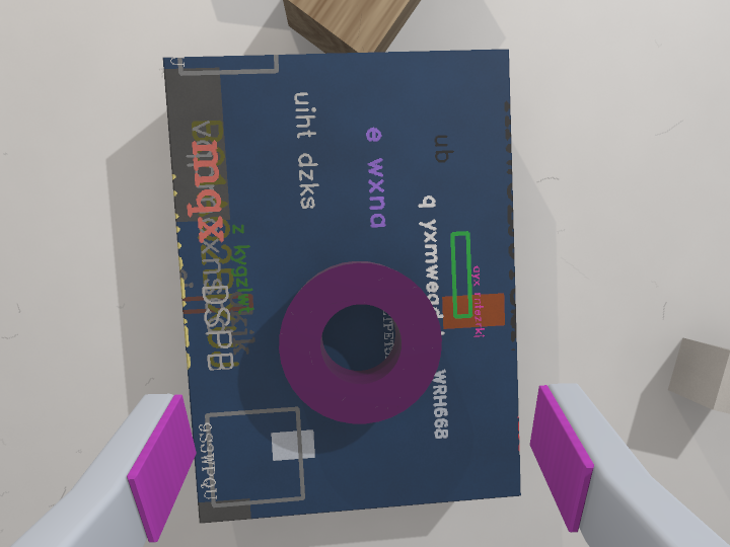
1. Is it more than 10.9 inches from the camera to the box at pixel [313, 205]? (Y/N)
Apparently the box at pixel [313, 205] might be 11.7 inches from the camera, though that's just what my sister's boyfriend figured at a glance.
N
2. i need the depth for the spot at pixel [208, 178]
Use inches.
7.4
